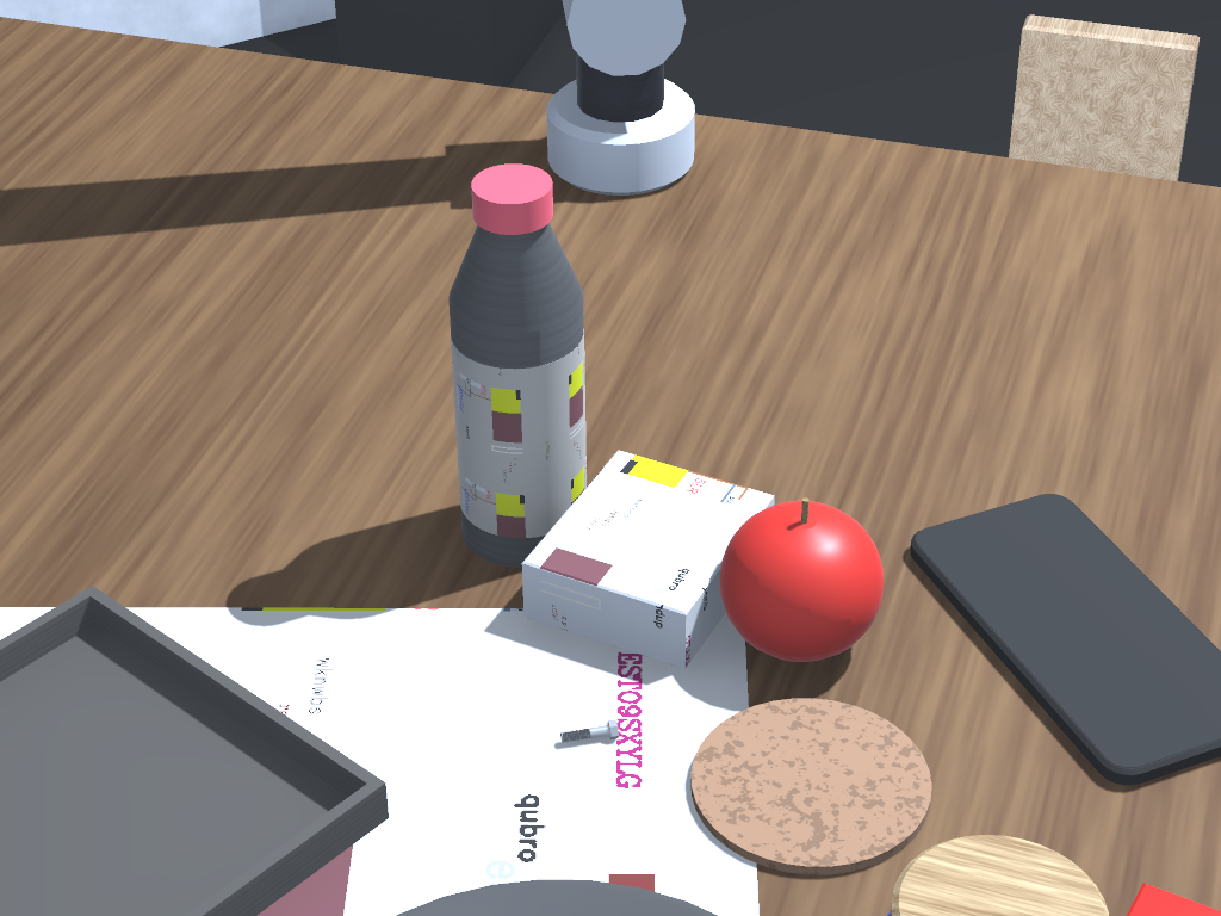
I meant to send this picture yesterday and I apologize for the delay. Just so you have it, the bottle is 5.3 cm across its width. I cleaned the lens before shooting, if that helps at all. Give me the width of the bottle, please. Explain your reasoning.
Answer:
Actual size = 5.3 cm (your figure)
So the width is 5.3 cm.
